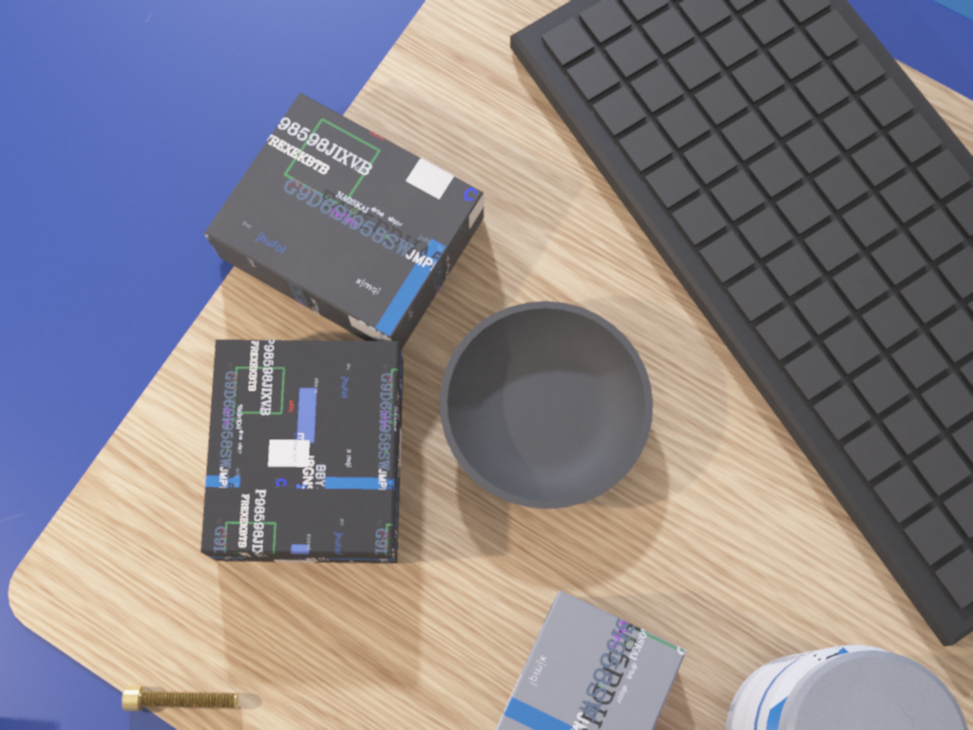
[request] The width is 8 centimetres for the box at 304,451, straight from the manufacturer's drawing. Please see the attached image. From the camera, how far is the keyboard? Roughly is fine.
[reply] 58 centimetres
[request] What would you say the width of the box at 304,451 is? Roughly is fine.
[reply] 8 centimetres
